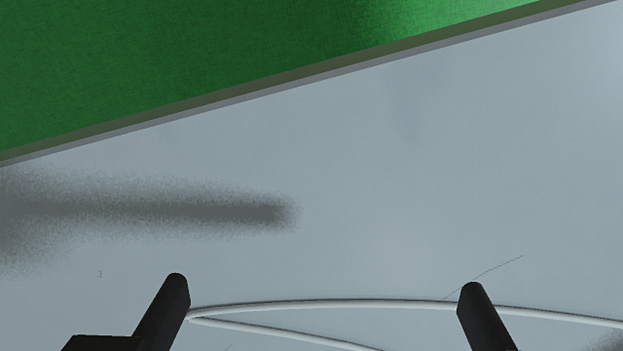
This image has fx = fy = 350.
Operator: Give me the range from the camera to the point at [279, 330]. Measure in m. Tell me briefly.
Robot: Estimated at 0.165 metres.
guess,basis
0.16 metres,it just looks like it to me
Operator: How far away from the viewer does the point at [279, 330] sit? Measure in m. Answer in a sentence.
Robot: The depth is 0.165 metres.
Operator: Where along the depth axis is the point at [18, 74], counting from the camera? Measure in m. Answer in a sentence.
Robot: I'd say 1.052 metres.
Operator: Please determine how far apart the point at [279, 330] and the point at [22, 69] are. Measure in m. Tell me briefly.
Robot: Straight line: 1.276 metres.
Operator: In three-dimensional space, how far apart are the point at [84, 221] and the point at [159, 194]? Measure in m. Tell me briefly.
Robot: Approximately 0.036 metres.
